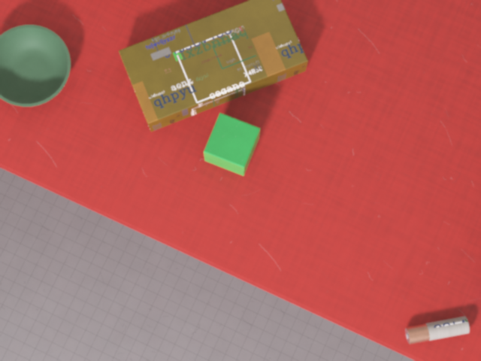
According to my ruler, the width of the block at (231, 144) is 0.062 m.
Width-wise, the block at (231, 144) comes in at 0.062 m.
